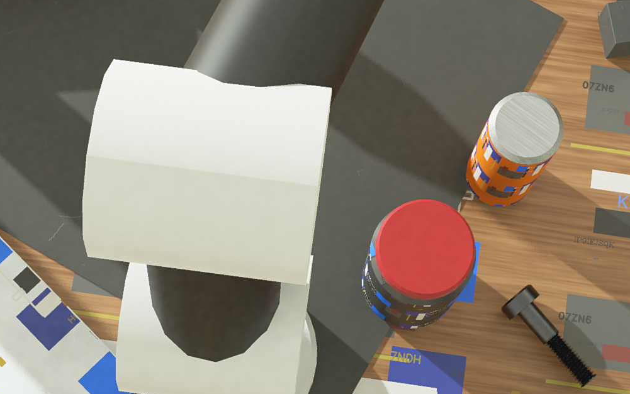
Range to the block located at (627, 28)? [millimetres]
about 1080 mm
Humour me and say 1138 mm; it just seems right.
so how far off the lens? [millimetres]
about 1080 mm
